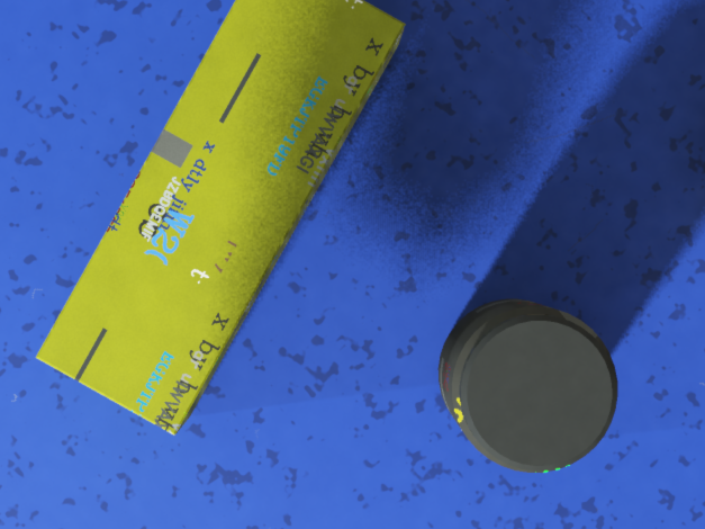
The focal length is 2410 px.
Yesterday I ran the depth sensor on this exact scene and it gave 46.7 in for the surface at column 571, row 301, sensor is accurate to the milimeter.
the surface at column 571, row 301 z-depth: 46.7 in
